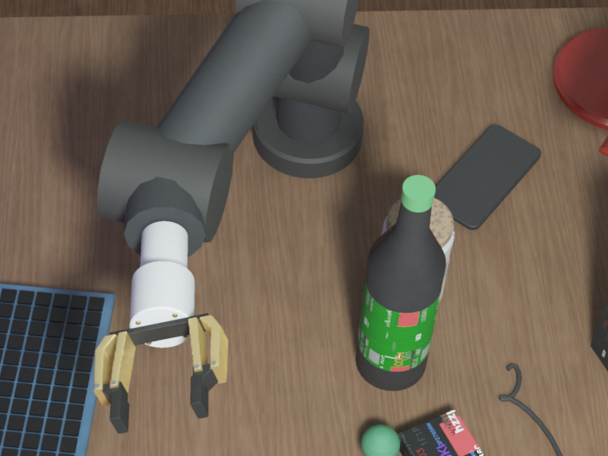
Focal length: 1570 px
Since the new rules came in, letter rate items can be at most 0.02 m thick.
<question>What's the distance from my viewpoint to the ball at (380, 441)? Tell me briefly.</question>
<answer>I'd estimate 1.58 m.</answer>
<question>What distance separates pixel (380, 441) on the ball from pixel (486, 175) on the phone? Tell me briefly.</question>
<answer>My estimate is 0.39 m.</answer>
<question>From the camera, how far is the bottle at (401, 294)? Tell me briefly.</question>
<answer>That's 1.51 m.</answer>
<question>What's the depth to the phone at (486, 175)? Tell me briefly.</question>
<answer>1.82 m from the camera.</answer>
